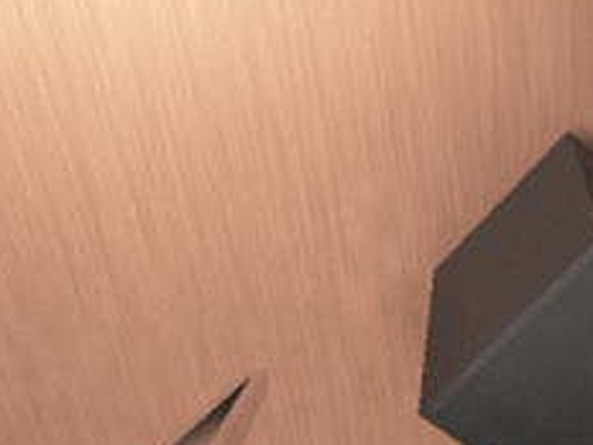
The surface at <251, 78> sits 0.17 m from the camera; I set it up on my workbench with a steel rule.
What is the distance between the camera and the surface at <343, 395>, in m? 0.202 m
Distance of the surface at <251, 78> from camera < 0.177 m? yes
